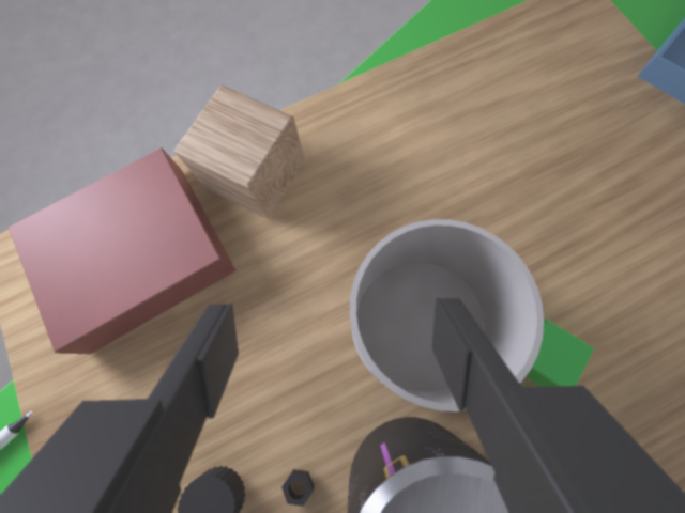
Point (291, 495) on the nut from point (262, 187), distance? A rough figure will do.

Around 7 inches

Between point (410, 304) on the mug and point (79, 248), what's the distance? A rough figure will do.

Around 8 inches

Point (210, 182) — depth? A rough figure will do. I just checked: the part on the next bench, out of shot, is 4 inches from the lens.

Around 10 inches

